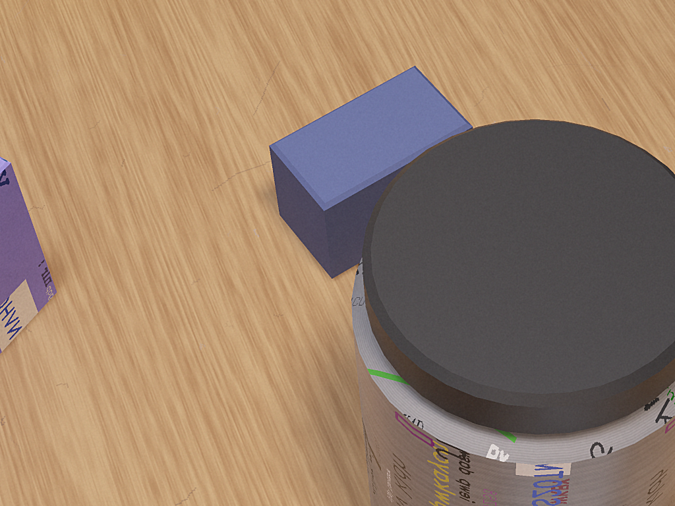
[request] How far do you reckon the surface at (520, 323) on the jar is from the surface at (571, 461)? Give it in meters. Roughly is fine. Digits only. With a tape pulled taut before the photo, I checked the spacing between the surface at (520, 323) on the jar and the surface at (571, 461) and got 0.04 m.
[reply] 0.04
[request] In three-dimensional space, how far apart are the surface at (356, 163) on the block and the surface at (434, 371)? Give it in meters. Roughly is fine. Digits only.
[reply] 0.18
